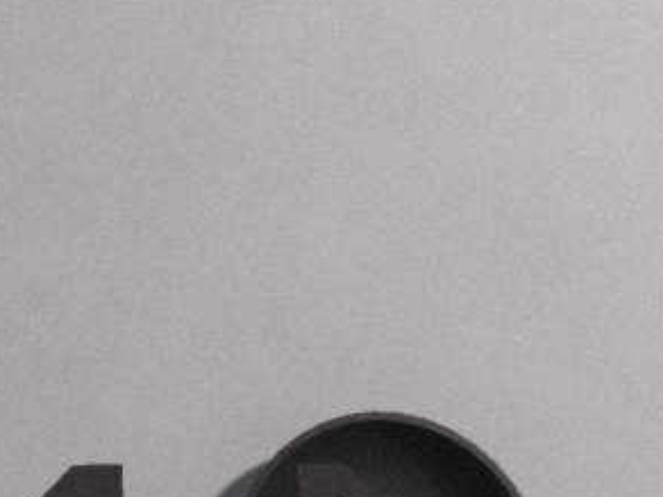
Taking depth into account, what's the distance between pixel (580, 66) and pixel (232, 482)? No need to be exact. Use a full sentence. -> A string stretched from pixel (580, 66) to pixel (232, 482) would measure 23 cm.
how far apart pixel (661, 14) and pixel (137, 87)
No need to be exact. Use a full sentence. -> A straight line from pixel (661, 14) to pixel (137, 87) would be 23 cm long.
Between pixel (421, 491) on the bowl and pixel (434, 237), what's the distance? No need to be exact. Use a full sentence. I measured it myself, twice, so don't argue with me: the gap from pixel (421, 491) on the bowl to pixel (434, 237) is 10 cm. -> As the crow flies, pixel (421, 491) on the bowl to pixel (434, 237) is 10 cm.
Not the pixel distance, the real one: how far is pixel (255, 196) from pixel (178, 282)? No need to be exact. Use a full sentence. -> Taking depth into account, pixel (255, 196) and pixel (178, 282) are 5 cm apart.
